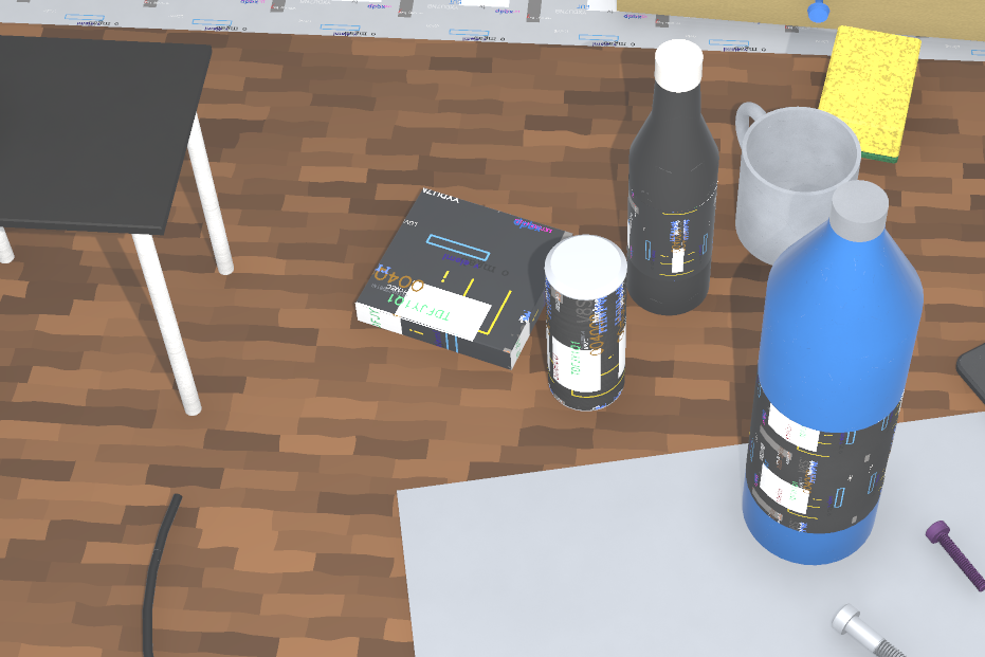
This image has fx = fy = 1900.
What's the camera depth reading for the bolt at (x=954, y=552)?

About 122 cm

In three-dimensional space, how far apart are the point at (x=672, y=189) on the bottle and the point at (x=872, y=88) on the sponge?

About 26 cm

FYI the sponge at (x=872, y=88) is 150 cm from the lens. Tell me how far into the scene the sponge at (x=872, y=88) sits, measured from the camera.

150 cm

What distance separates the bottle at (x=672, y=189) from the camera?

About 130 cm

